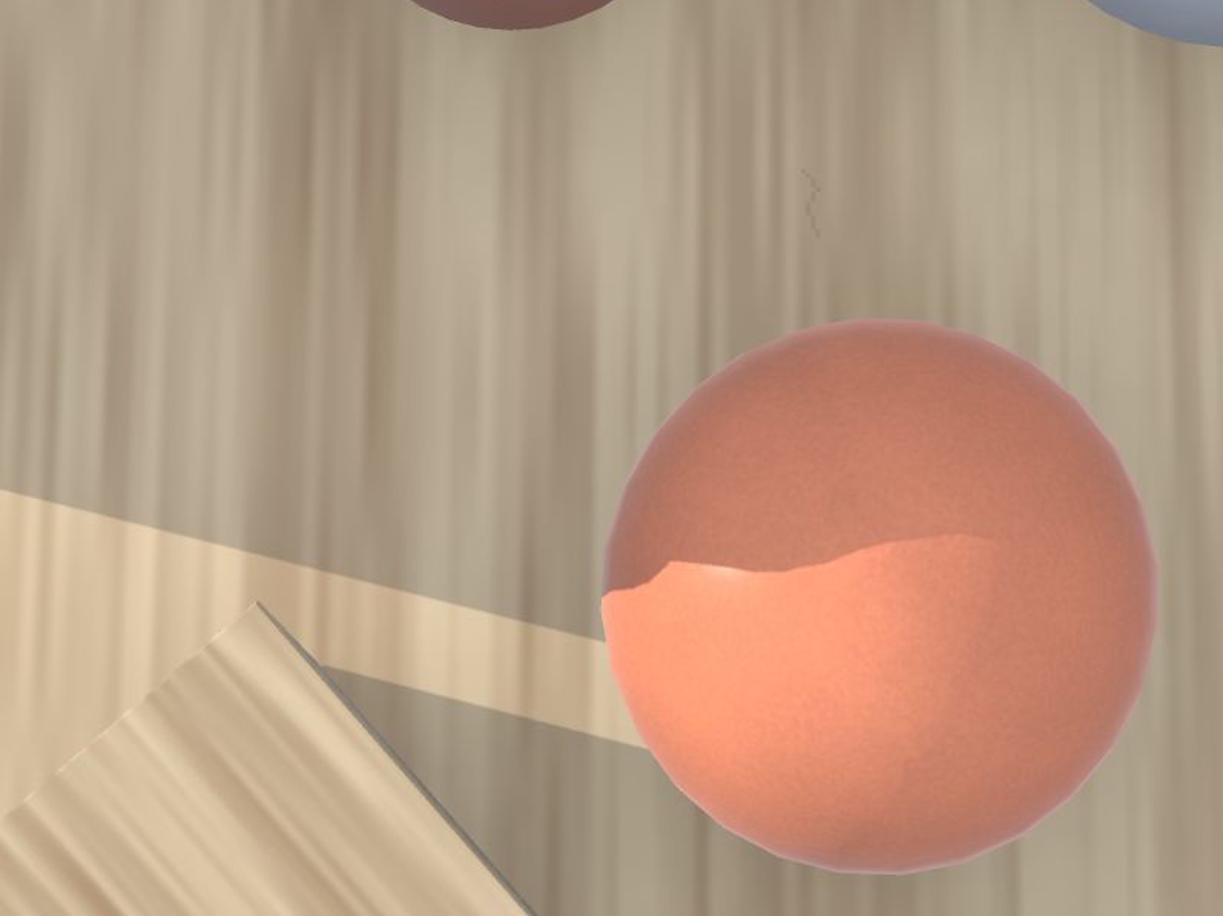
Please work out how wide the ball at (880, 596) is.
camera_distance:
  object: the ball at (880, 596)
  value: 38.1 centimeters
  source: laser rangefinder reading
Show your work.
Distance = 38.1 cm, as given
Edge pixels: (611, 527), (1146, 665)
Span in the image = sqrt((1146 - 611)**2 + (665 - 527)**2) = 553 px
Focal length ~ 4060 px
Actual span = distance * span in the image / focal length = 38.1 * 553 / 4060 = 5.2 cm
